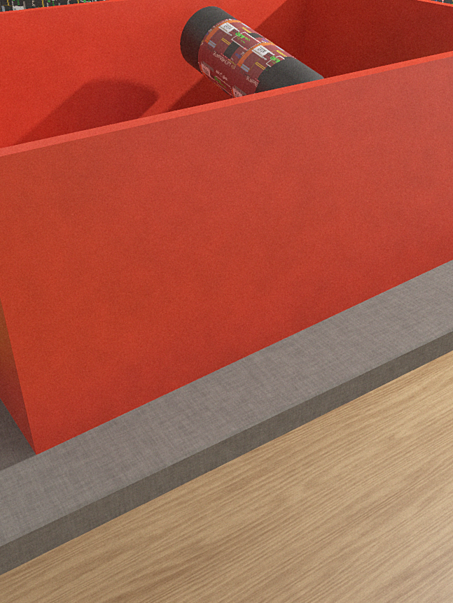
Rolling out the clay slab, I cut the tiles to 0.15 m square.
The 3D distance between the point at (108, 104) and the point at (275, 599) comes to 0.949 m.
